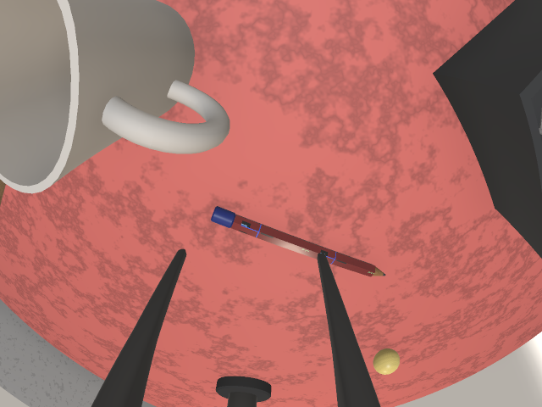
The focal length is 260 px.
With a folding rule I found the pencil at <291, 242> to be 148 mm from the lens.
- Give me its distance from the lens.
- 148 mm
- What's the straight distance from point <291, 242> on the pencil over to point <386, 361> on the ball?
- 187 mm
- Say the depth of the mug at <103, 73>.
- 46 mm
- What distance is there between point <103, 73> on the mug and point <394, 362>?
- 303 mm
